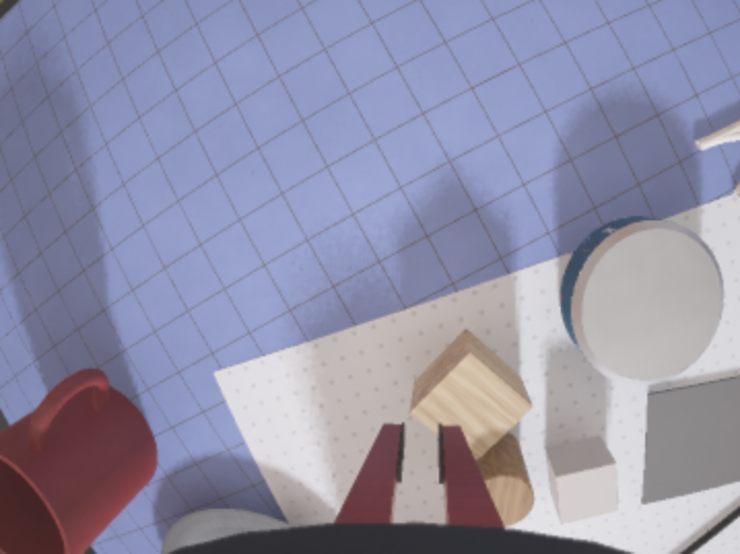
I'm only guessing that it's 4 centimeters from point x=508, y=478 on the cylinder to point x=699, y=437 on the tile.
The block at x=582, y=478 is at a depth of 25 centimeters.
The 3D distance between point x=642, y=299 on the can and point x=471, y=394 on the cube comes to 9 centimeters.
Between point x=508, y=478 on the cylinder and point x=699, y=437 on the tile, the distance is 14 centimeters.
